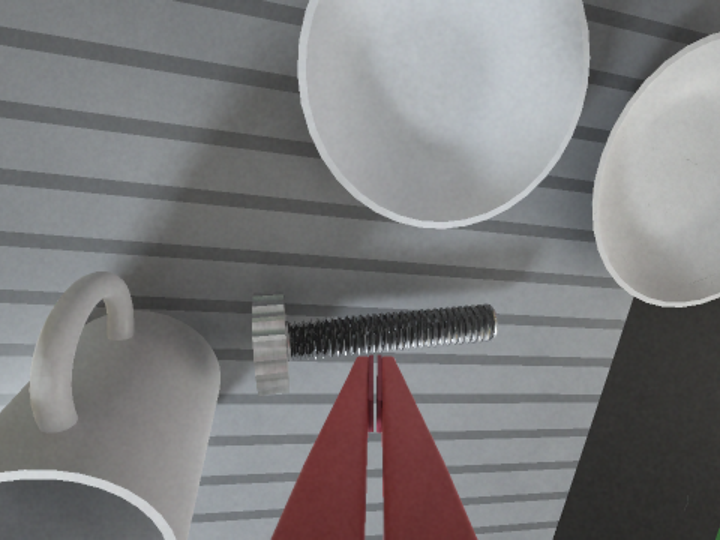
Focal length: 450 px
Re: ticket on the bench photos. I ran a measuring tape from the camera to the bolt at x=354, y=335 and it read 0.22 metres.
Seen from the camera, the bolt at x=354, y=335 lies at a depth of 0.22 metres.
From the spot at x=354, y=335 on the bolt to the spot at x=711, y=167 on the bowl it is 0.23 metres.
